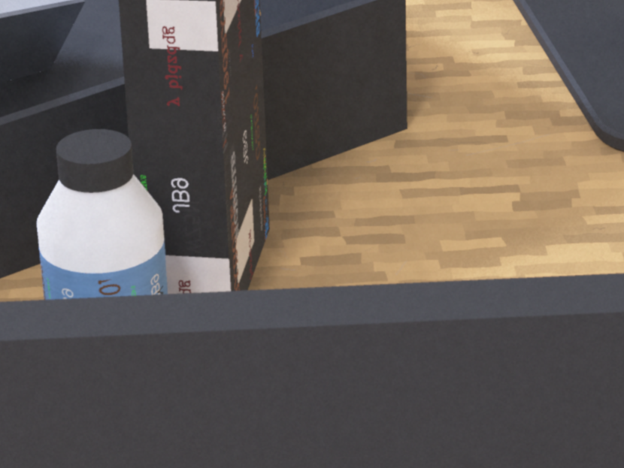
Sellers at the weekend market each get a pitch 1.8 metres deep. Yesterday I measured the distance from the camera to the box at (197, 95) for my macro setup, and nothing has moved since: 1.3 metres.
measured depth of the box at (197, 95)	1.3 metres
